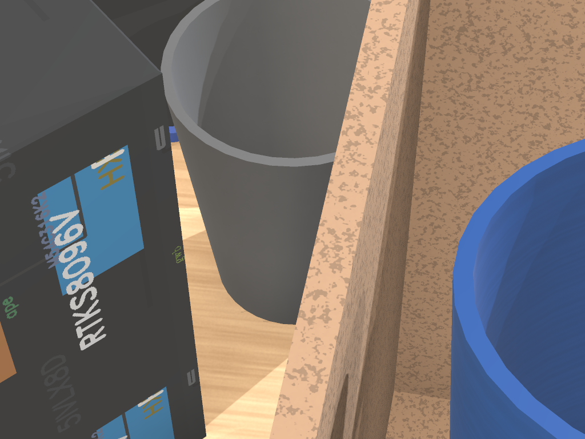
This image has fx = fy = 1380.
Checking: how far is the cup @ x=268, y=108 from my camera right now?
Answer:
~0.45 m.
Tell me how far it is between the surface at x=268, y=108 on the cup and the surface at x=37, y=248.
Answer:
~0.152 m.
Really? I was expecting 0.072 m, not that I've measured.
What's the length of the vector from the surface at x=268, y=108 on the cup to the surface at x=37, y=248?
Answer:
~0.152 m.
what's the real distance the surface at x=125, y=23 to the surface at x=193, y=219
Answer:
~0.094 m.
